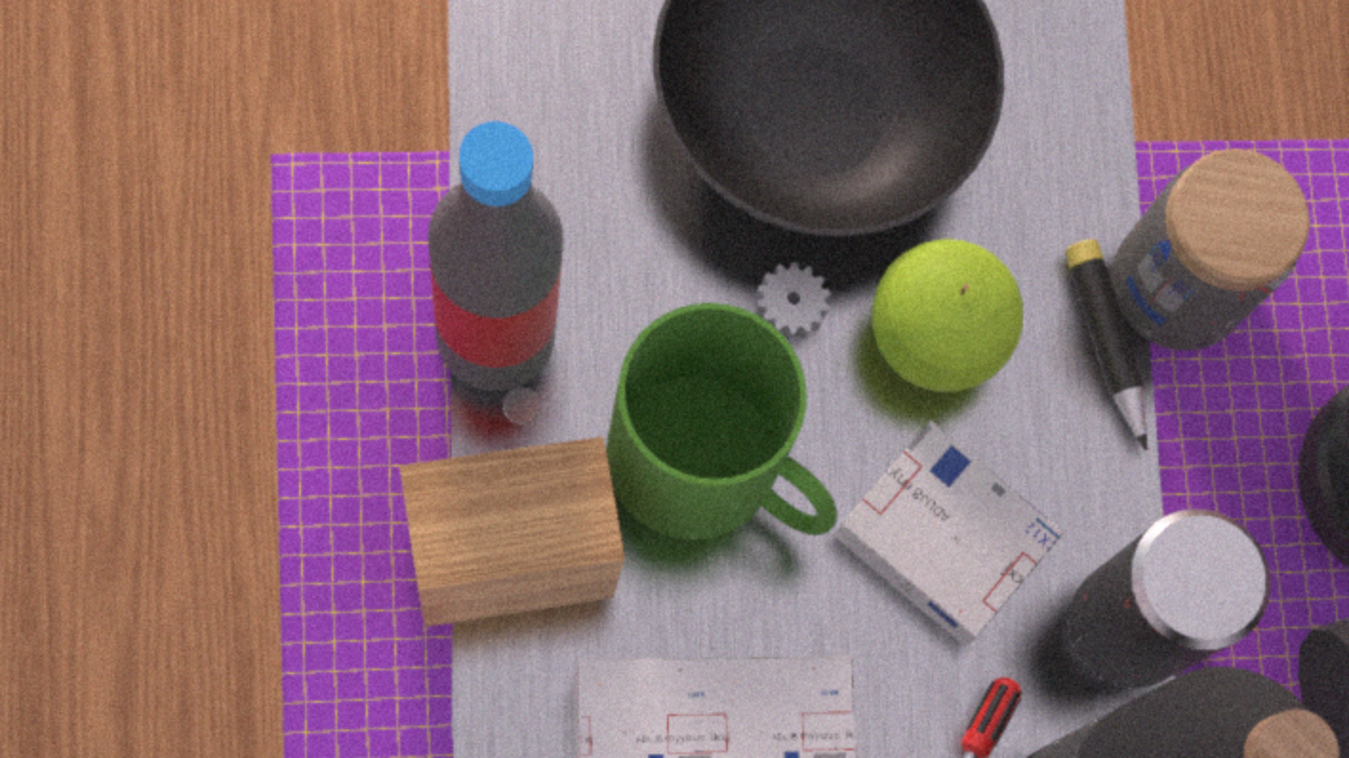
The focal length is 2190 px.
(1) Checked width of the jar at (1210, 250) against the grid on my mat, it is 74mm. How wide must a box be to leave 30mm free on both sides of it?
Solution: 134mm
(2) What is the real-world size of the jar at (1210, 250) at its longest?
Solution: about 114mm
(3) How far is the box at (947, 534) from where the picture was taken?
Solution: about 1096mm
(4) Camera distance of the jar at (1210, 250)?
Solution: about 1059mm
